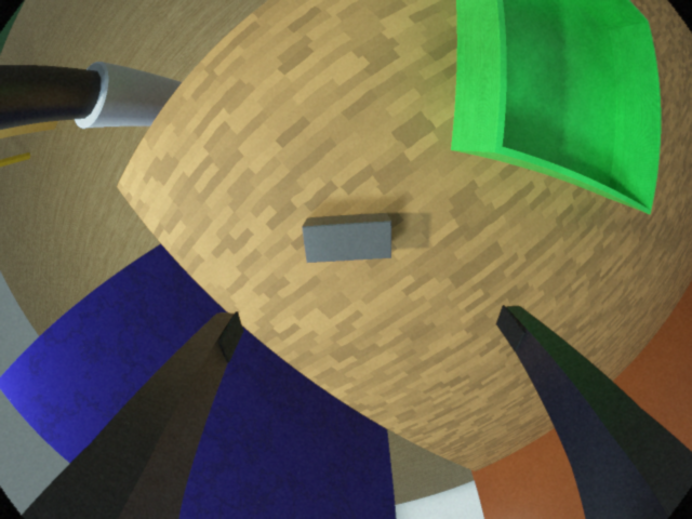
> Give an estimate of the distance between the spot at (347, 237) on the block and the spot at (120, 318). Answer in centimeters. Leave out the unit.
54.6
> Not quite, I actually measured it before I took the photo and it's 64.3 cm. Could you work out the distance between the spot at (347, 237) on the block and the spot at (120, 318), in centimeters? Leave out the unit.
64.3
